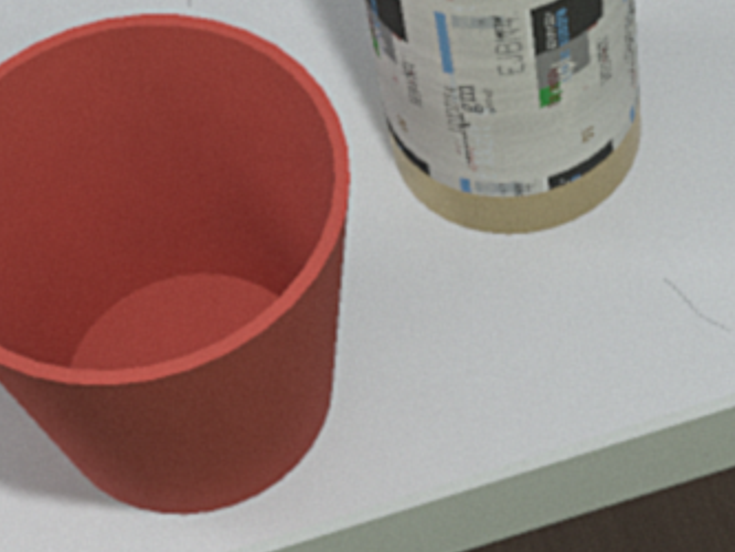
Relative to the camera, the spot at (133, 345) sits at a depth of 578 millimetres.
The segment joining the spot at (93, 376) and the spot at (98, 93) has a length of 81 millimetres.
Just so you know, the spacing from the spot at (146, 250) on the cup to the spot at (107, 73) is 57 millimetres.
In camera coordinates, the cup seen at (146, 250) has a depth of 627 millimetres.
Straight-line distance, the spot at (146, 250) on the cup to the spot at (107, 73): 57 millimetres.
